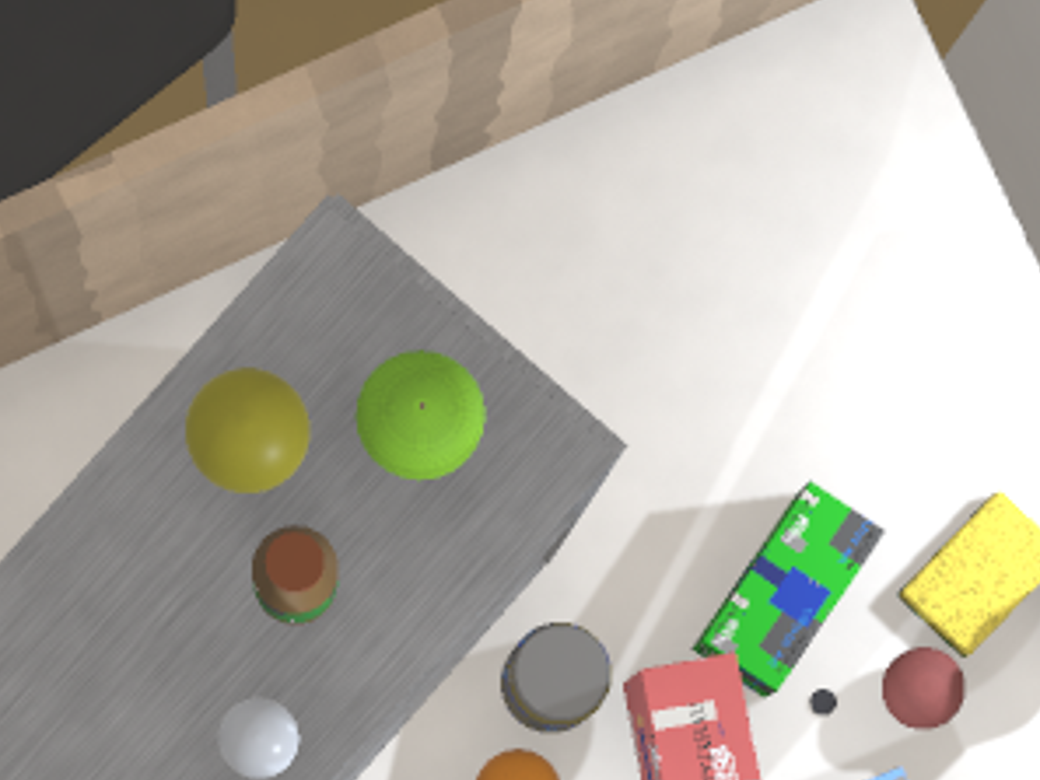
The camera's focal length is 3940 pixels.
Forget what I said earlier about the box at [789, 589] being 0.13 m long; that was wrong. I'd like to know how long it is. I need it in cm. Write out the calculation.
Depth ≈ 265.8 cm
Endpoints: (738, 663), (846, 504)
Apparent span = √((846 − 738)² + (663 − 504)²) = 192 px
True span = depth × apparent span / focal length = 265.8 × 192 / 3940 = 13.0 cm
